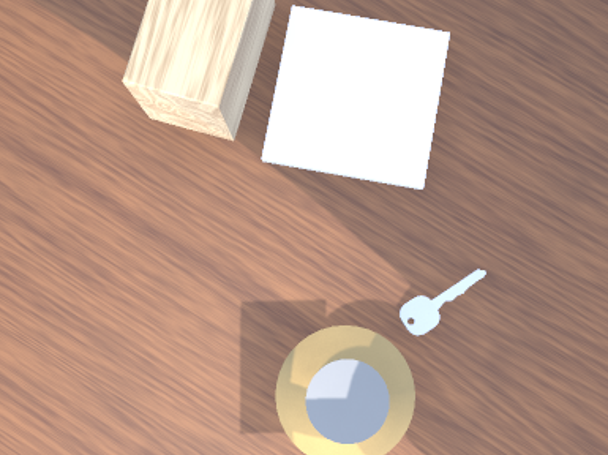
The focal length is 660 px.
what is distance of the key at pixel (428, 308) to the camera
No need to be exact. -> 36 cm
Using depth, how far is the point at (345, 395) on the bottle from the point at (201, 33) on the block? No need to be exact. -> 20 cm
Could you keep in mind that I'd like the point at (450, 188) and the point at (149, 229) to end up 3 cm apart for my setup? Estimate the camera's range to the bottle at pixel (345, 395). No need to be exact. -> 23 cm
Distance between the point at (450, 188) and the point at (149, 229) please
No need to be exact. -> 17 cm
